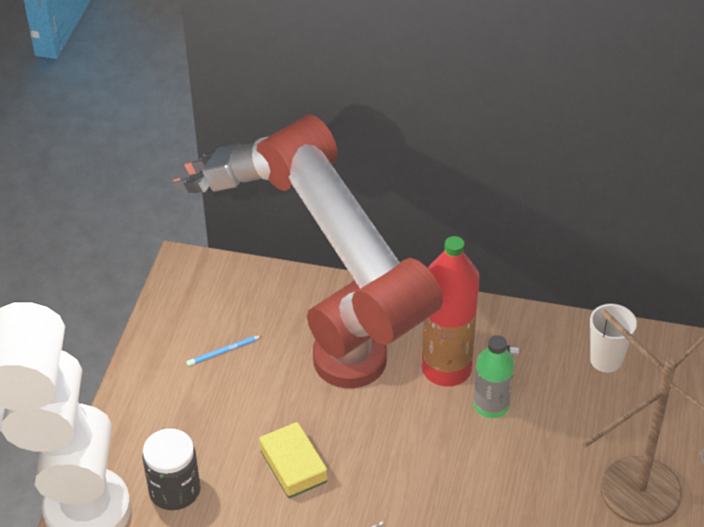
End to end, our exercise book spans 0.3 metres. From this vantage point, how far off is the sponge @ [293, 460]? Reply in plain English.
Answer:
The sponge @ [293, 460] sits about 2.42 metres away.
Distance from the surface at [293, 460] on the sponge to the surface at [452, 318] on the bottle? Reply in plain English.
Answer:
About 0.35 metres apart.
